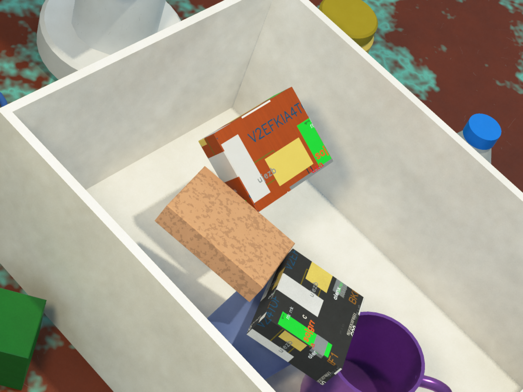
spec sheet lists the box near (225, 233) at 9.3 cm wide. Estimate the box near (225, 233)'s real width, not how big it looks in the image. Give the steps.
Real size = 9.3 cm (given)
Answer: 9.3 cm
